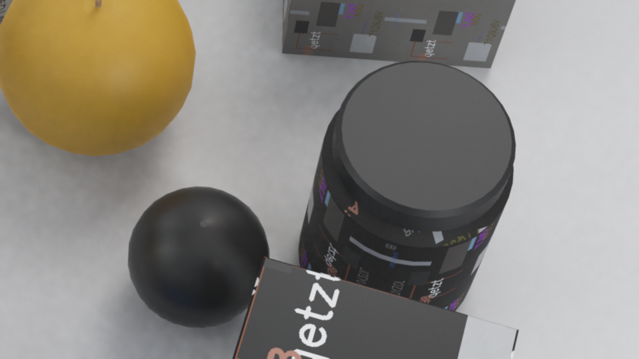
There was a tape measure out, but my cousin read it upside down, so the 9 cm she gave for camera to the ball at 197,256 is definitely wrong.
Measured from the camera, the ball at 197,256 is 75 cm away.
